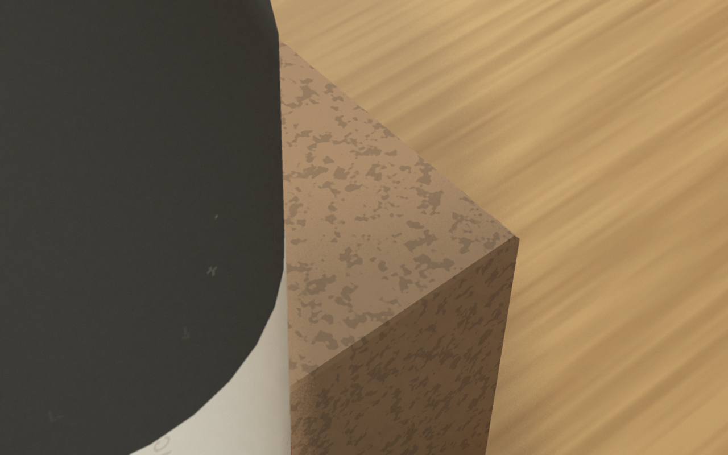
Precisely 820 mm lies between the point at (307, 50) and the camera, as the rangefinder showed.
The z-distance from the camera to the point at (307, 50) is 820 mm.
